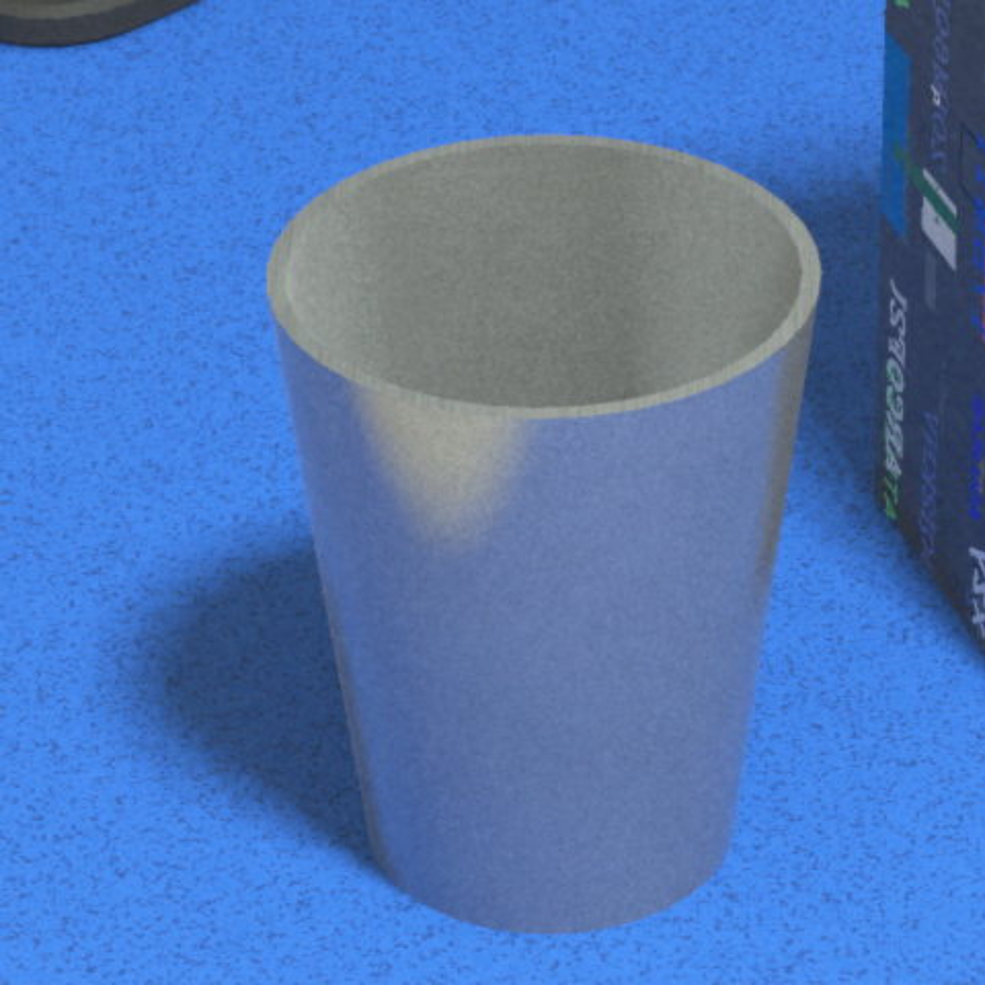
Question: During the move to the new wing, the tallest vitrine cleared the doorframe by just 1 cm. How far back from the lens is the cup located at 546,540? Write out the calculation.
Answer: Actual span ≈ 12.8 cm
Opposite edges: (443, 912), (565, 136)
Span in pixels = √((565 - 443)² + (912 - 136)²) = 786 px
Focal length ≈ 5760 px
Depth = focal length × actual span / span in pixels = 5760 × 12.8 / 786 = 93.8 cm
